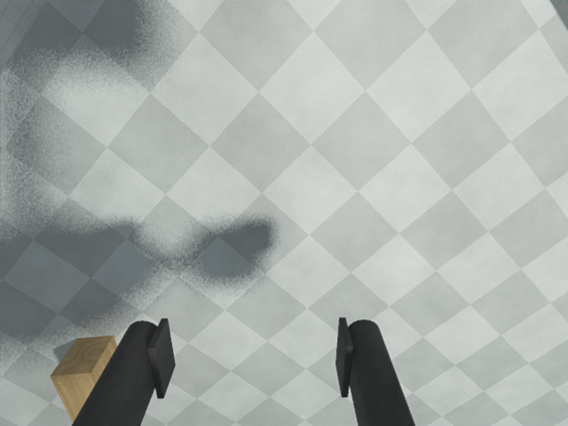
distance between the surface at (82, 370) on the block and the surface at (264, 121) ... 21.8cm
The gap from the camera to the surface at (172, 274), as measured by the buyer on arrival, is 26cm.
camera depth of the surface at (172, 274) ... 26cm
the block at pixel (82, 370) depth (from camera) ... 25cm
